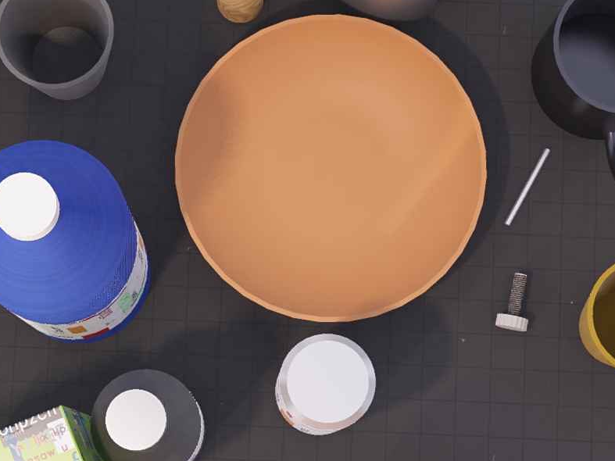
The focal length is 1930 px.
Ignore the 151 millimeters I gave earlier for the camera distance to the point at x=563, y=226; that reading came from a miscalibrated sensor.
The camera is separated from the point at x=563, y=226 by 1214 millimeters.
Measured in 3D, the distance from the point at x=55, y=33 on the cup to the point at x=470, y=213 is 285 millimeters.
